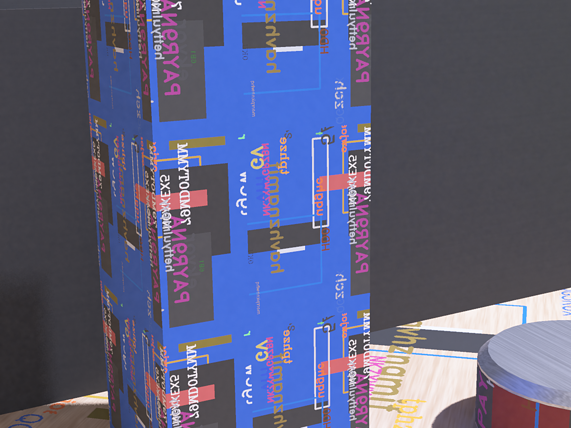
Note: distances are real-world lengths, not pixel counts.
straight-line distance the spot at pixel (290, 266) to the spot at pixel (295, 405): 0.05 meters.
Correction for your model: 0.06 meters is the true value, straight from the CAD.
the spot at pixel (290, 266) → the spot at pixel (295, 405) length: 0.06 meters.
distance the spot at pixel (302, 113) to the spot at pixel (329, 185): 0.032 meters.
